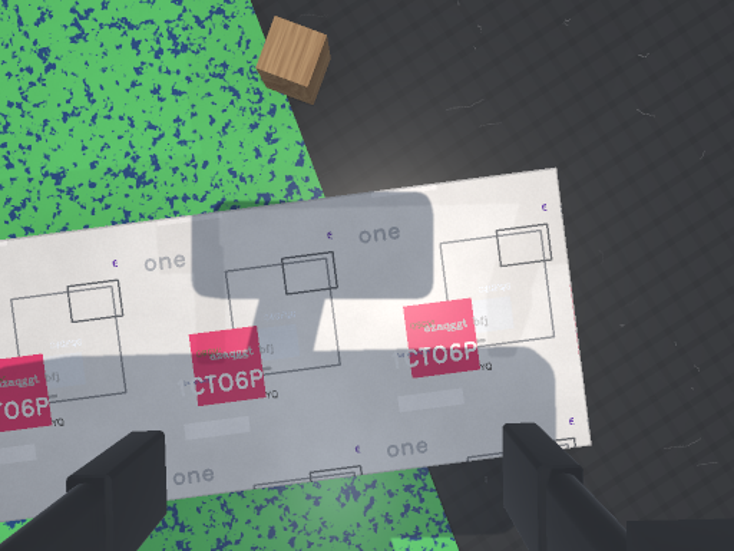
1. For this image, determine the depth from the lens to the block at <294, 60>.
~22.1 cm
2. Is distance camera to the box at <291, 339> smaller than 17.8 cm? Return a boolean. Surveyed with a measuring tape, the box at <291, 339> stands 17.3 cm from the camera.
true
